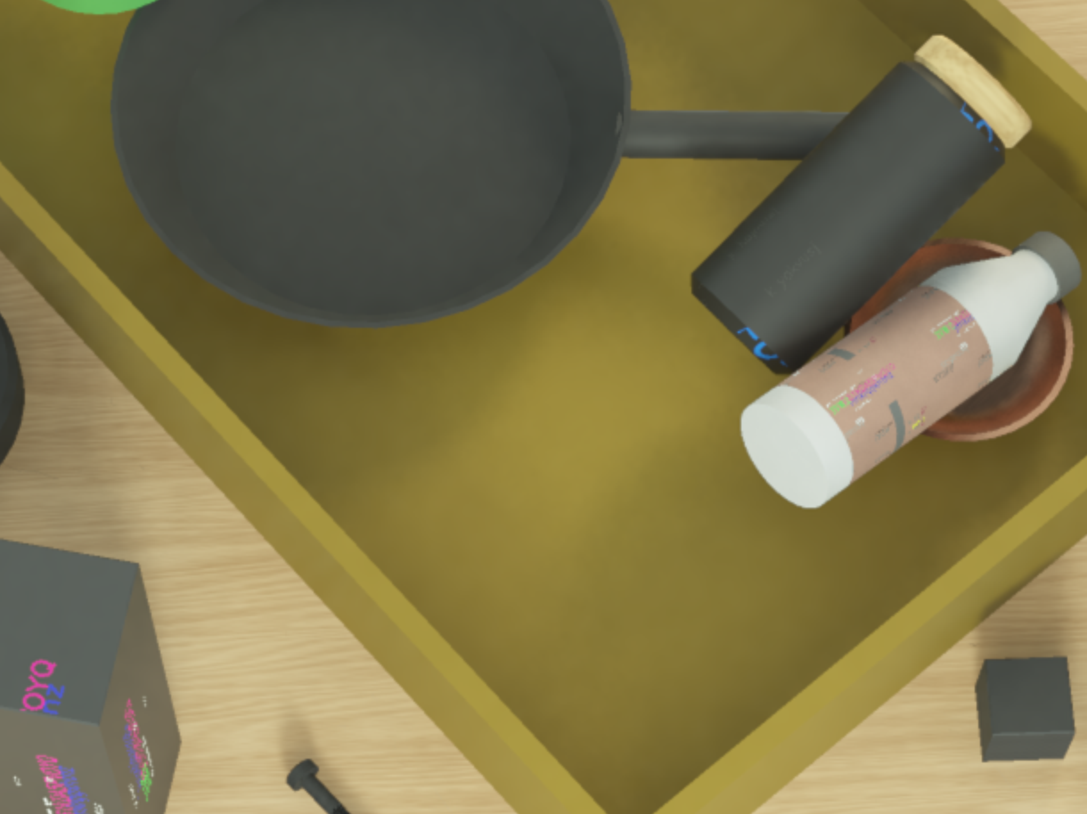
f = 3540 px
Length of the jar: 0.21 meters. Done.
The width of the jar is 0.08 meters.
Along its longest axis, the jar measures 0.21 meters.
